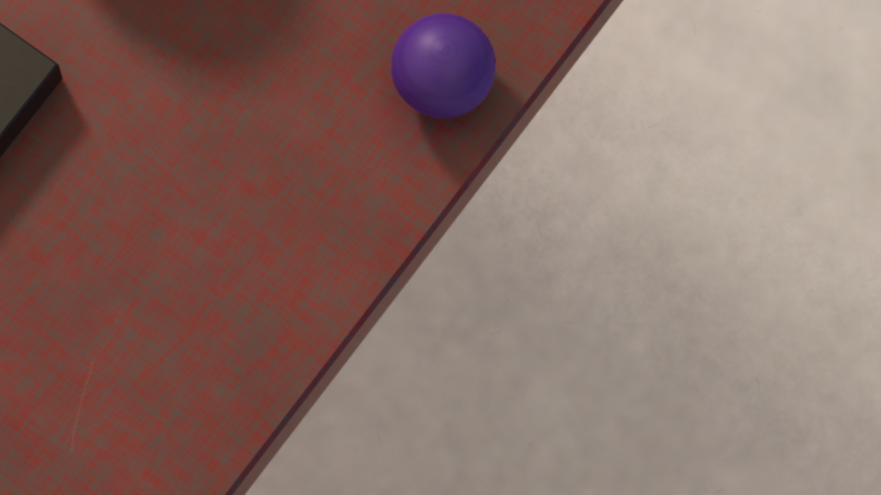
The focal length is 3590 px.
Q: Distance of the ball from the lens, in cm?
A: approx. 134 cm
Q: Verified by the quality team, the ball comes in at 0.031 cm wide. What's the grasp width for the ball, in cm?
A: About 4 cm, going by the photo. Is 0.031 cm a typo?
